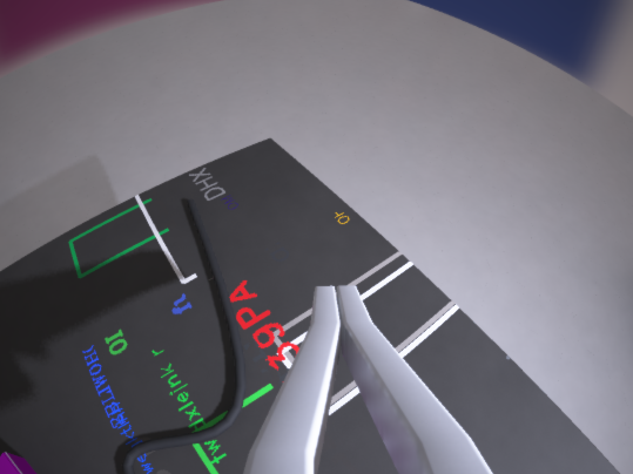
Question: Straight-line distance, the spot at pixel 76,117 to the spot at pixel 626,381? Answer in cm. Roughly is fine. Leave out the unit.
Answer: 314

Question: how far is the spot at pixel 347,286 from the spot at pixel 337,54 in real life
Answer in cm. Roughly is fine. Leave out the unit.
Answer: 278

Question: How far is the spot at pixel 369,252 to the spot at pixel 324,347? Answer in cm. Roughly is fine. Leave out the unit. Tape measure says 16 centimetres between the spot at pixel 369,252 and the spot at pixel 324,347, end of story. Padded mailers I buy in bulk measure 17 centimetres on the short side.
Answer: 16

